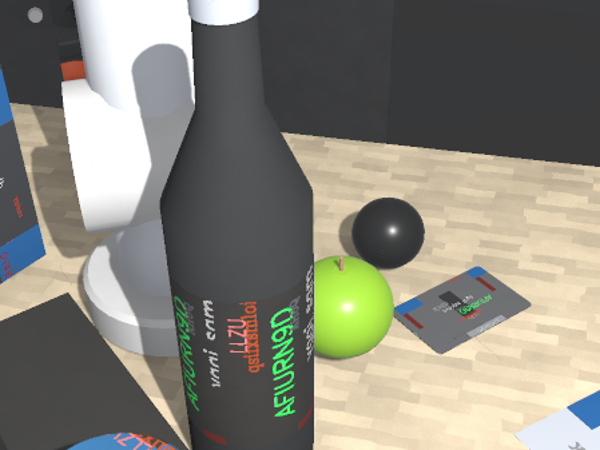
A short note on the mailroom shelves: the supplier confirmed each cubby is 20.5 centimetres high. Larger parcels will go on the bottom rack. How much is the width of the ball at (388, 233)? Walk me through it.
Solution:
Distance ≈ 66.1 cm
Endpoints: (352, 233), (424, 233)
Apparent span = 424 - 352 = 72 px
Focal length ≈ 910 px
Physical span = distance · apparent span / focal length = 66.1 · 72 / 910 = 5.2 cm
